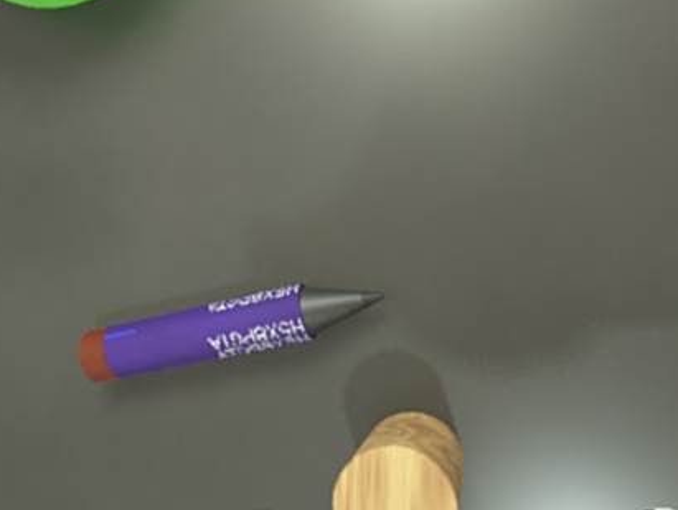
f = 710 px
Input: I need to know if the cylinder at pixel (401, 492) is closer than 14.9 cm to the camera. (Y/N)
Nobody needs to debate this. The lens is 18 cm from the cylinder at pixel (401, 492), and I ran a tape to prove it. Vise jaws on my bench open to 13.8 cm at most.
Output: N.
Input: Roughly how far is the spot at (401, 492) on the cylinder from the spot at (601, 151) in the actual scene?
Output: 11.6 cm.
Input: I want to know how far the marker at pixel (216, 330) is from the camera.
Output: 22 cm.
